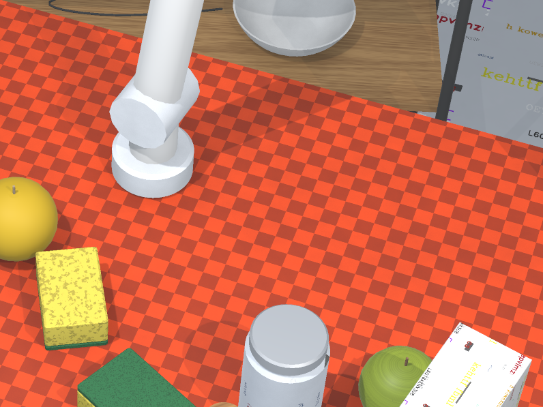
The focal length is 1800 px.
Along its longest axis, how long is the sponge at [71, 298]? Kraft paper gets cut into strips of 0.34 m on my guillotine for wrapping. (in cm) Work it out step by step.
Depth ≈ 168.2 cm
Edge pixels: (66, 249), (78, 347)
Span in the image = √((78 − 66)² + (347 − 249)²) = 99 px
Actual span = depth × span in the image ÷ focal length = 168.2 × 99 ÷ 1800 = 9.3 cm
